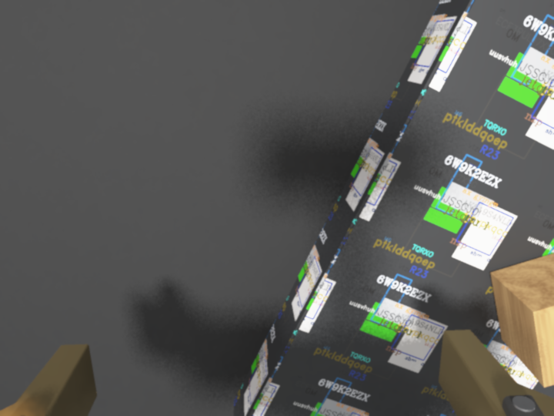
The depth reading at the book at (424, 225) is 187 millimeters.
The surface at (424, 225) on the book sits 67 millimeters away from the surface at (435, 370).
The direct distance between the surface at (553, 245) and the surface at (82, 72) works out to 196 millimeters.
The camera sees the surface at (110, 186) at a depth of 203 millimeters.
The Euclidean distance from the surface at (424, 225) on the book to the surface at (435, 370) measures 67 millimeters.
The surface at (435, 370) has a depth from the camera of 208 millimeters.
